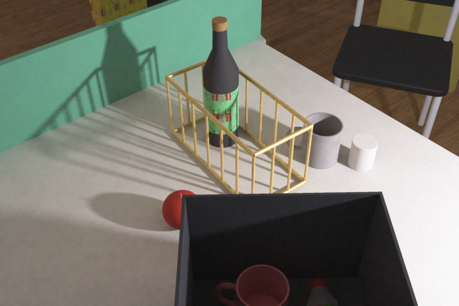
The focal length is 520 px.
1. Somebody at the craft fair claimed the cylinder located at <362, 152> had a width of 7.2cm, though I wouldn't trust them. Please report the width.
Approx. 5.2cm.
